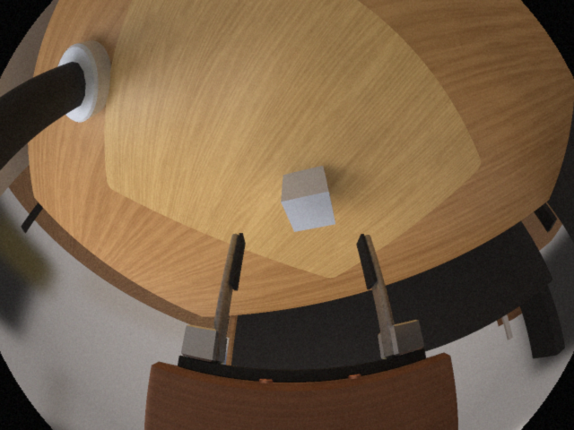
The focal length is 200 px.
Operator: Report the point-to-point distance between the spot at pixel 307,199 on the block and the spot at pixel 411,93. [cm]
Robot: approx. 13.1 cm
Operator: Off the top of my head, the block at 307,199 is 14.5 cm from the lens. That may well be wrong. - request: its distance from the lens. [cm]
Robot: approx. 15.8 cm
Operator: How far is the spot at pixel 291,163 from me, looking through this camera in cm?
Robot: approx. 17.9 cm
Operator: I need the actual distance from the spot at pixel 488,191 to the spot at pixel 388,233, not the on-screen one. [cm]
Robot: approx. 18.1 cm
